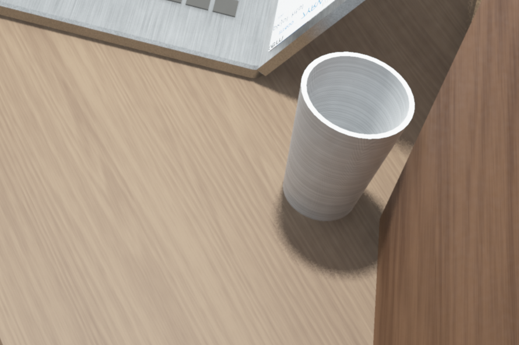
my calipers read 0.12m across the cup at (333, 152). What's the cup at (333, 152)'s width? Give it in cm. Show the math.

Physical size = 12.0 cm (given)
So the width is 12.0 cm.
